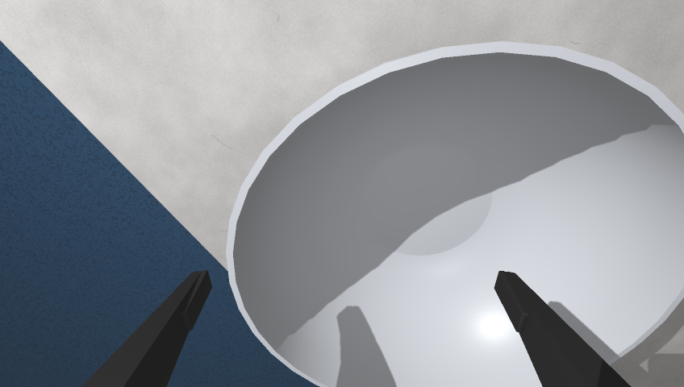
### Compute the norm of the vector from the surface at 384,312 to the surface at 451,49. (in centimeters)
Looks like 18 cm.

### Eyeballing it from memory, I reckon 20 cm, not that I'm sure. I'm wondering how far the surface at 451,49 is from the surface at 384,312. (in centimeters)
roughly 18 cm

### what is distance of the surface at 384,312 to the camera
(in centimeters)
23 cm or so.

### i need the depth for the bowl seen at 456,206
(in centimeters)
Close to 21 cm.

